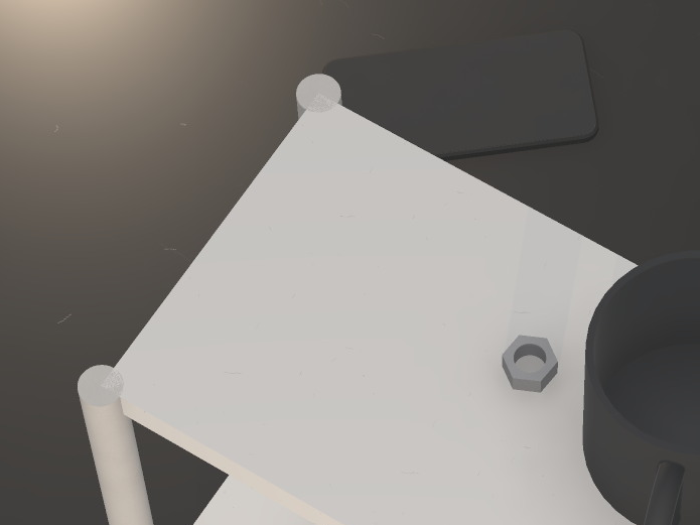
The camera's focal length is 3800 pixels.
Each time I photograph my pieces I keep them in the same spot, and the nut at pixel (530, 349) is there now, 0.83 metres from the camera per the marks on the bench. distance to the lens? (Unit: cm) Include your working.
Depth ≈ 83.0 cm, as given
No estimate is needed, so the answer is 83.0 cm.
